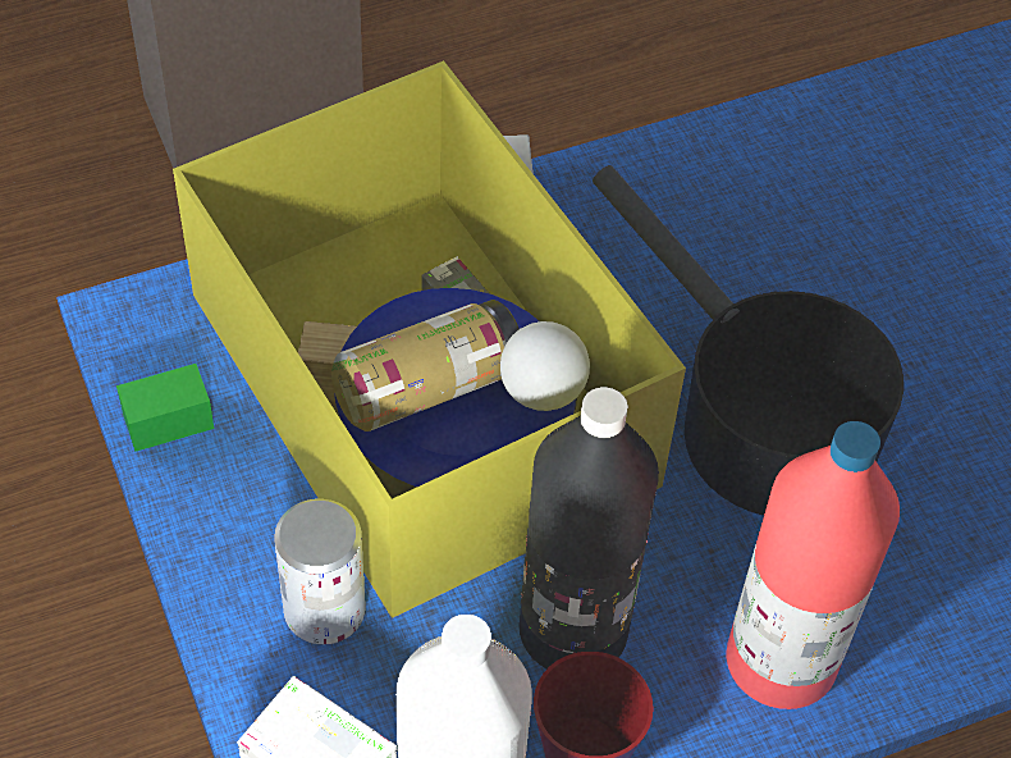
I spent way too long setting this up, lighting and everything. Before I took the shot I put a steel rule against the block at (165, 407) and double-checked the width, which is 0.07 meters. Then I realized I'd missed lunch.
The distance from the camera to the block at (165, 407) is 1.52 meters.
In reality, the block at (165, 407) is 0.07 meters wide.
